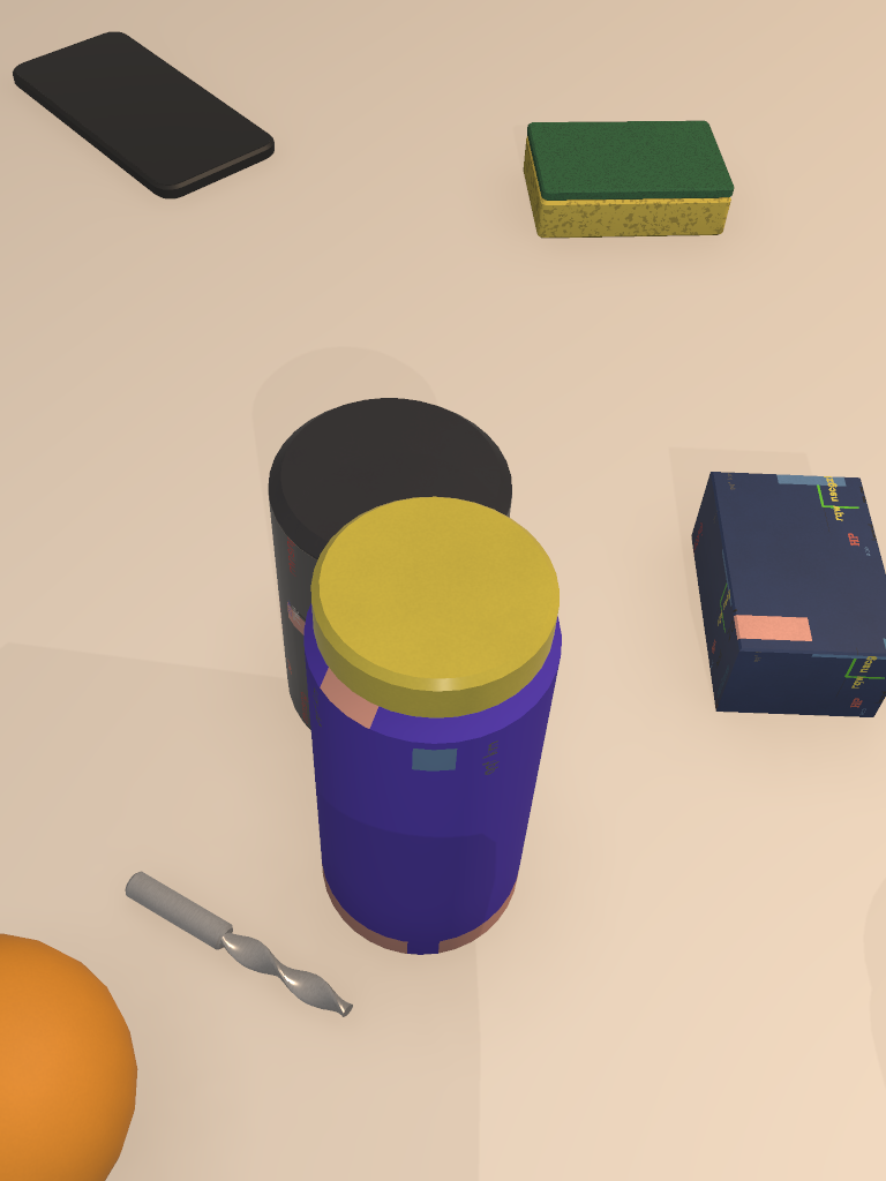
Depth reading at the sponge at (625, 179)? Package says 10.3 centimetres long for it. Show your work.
Real span ≈ 10.3 cm (from the question)
Endpoints: (525, 180), (729, 177)
Span in the image = √((729 - 525)² + (180 - 177)²) = 204 px
Focal length ≈ 1240 px
Depth = focal length × real span / span in the image = 1240 × 10.3 / 204 = 62.6 cm
